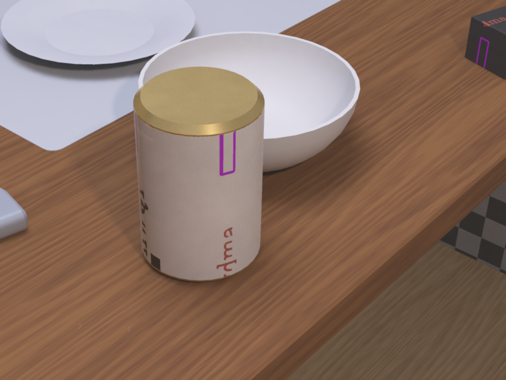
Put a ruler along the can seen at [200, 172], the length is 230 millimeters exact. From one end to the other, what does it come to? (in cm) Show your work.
Actual size ≈ 23.0 cm (given)
So the length is 23.0 cm.
